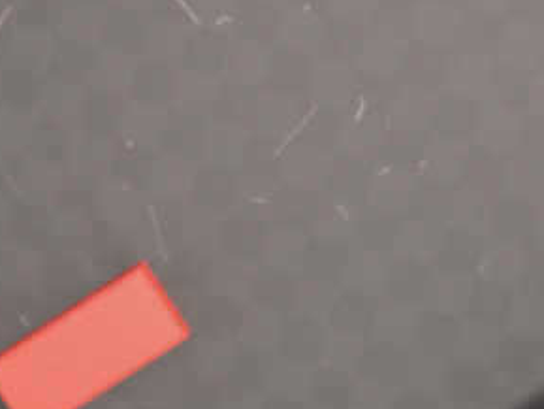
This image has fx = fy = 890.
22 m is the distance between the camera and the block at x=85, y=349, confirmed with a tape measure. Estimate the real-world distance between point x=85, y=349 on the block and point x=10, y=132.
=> roughly 5.9cm
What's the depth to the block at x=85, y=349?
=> I think there's been a mix-up: it looks like 22cm, not 22 m.
